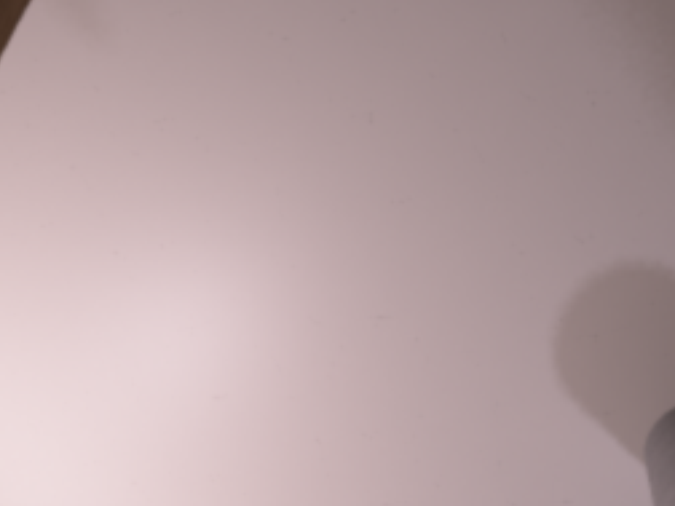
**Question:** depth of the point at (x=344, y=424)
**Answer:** 13.7 inches.

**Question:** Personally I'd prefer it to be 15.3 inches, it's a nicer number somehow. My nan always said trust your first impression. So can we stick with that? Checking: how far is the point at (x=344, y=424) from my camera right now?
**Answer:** 13.7 inches.

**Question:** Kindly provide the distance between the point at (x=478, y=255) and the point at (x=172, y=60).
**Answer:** 8.6 inches.

